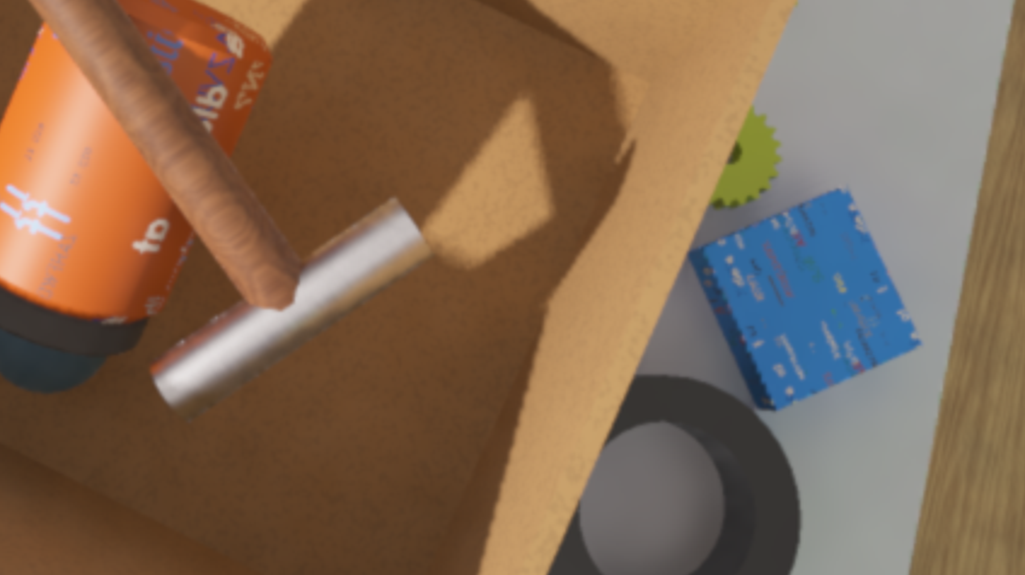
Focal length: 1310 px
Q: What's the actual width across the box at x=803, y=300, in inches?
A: 3.2 inches
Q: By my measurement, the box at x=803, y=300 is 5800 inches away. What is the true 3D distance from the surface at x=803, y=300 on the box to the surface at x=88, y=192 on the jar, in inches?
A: 12.8 inches
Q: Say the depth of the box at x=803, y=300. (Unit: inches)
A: I think there's been a mix-up: it looks like 23.6 inches, not 5800 inches.
